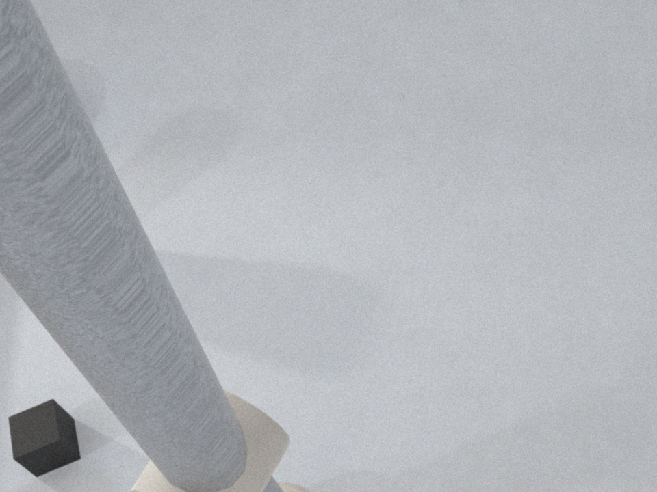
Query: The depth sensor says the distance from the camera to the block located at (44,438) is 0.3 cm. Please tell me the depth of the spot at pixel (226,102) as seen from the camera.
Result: Estimated at 86.6 cm.
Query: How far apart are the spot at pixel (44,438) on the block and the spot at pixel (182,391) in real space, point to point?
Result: I'd say 34.3 cm.
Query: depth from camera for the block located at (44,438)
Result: It looks closer to 65.1 cm, so I'd double-check that 0.3 cm.
